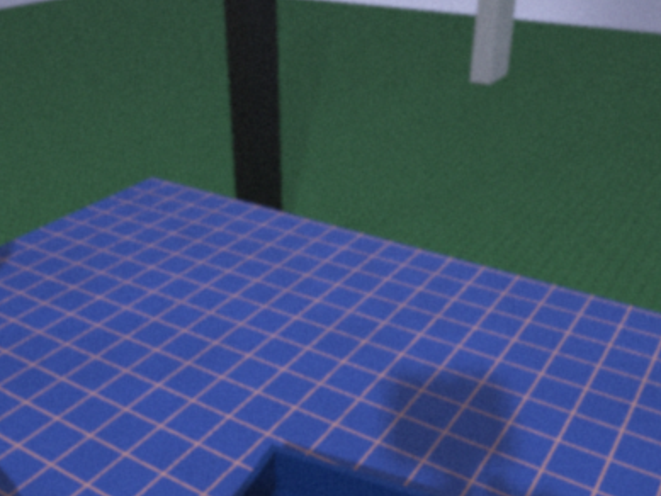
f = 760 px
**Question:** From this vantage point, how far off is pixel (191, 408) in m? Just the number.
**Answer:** 0.332

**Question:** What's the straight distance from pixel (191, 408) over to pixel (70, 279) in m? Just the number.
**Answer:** 0.147

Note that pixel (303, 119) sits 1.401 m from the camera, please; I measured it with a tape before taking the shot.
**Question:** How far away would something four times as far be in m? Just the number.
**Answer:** 5.604

